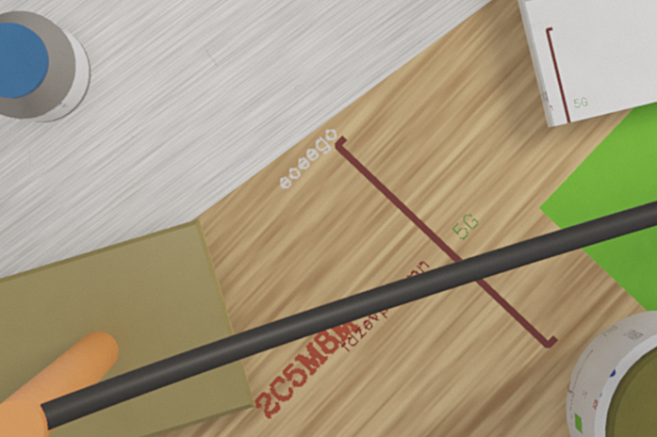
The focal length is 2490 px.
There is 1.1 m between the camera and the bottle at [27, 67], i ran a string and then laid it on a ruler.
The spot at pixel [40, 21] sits 1.14 m from the camera.
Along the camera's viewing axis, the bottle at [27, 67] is 1.1 m out.
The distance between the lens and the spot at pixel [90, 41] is 1.25 m.
